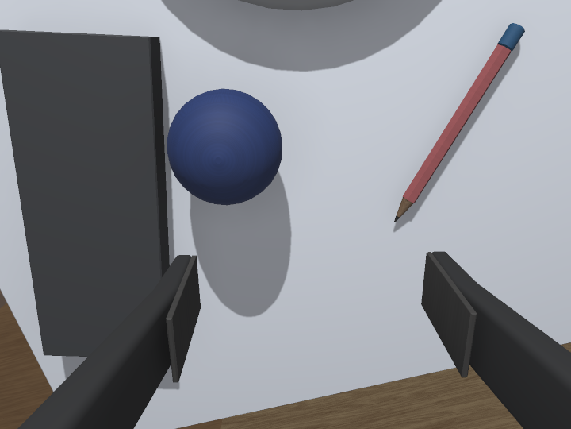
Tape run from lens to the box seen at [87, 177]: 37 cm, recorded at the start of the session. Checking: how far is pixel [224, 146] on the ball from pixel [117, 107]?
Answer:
10 cm
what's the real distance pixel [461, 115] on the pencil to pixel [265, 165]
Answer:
17 cm
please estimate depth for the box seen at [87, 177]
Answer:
37 cm
